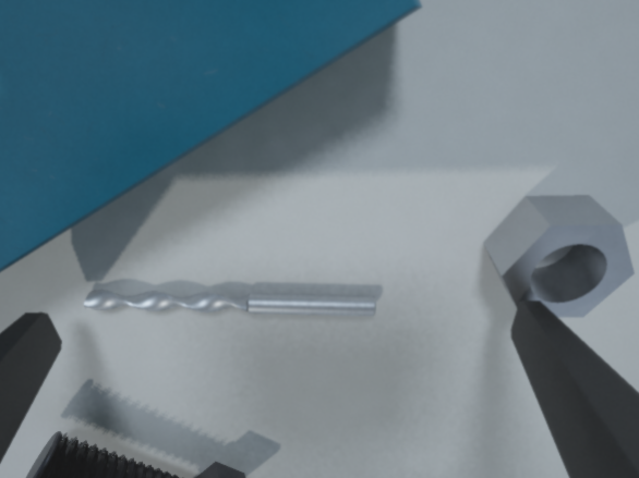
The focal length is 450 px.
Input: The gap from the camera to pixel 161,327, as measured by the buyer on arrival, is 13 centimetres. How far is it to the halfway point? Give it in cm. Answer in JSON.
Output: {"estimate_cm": 6.5}
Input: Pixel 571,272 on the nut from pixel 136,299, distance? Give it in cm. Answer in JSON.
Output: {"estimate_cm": 11.3}
